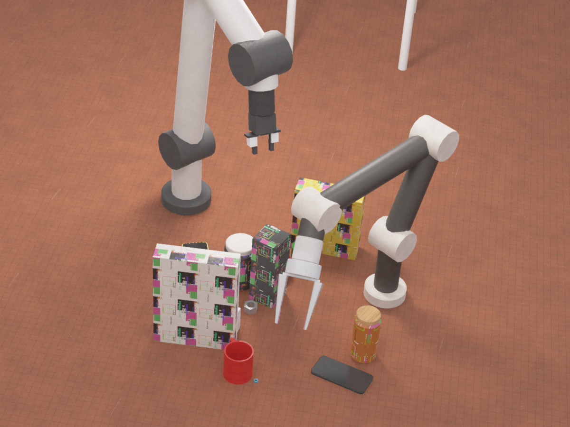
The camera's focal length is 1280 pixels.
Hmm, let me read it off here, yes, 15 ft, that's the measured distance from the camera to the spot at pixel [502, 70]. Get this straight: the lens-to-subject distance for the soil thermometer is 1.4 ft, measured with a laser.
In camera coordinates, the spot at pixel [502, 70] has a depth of 15 ft.
